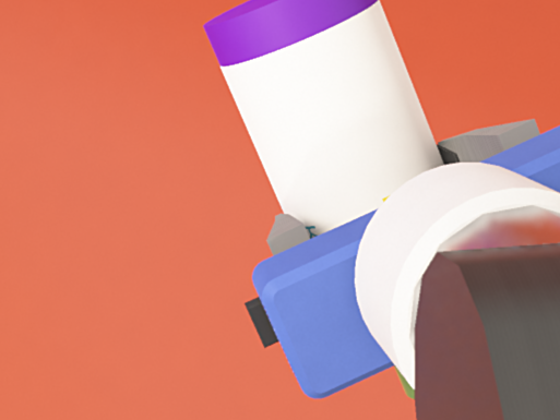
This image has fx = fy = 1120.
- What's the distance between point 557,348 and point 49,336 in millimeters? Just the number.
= 1467
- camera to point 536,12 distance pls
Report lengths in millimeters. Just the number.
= 1930
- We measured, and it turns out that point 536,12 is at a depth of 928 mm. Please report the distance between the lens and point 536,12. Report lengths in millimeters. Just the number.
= 928
